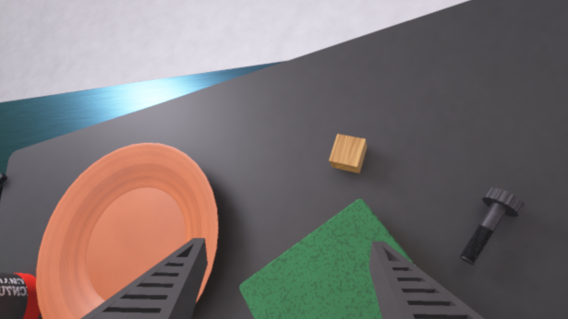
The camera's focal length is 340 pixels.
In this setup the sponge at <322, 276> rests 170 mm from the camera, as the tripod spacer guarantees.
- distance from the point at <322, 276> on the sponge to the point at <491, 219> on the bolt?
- 89 mm
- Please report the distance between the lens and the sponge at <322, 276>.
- 170 mm
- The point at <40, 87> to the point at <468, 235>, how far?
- 1435 mm
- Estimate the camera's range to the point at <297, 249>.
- 179 mm
